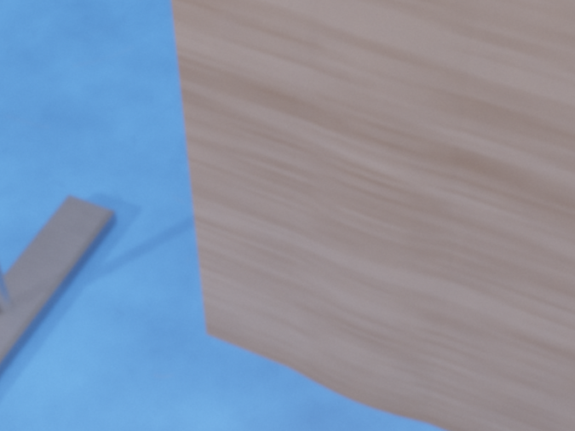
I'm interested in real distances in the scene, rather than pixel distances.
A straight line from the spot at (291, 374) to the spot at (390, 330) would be 0.151 meters long.
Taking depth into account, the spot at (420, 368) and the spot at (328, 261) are 0.058 meters apart.
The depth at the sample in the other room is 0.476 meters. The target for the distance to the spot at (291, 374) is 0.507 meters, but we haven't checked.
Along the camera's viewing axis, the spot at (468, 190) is 0.316 meters out.
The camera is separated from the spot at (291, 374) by 0.522 meters.
